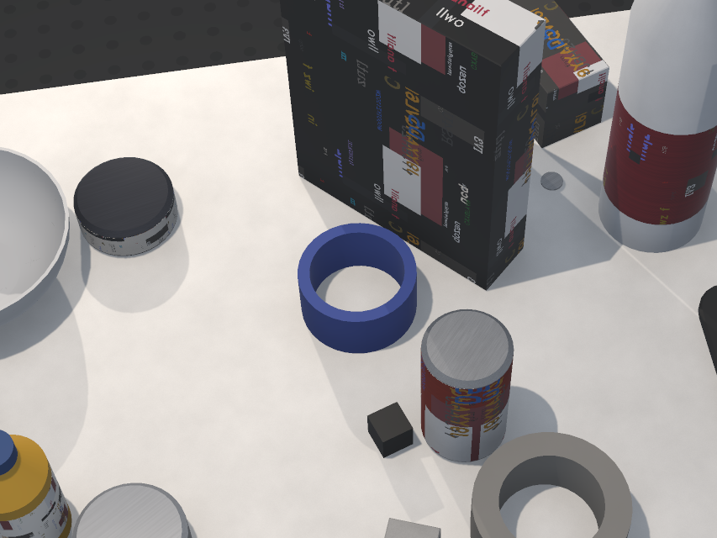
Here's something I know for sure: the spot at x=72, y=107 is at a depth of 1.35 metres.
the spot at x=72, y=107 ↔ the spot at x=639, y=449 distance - 0.59 metres.
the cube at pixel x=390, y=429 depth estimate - 1.13 metres.
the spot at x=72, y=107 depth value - 1.35 metres.
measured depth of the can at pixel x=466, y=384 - 1.04 metres.
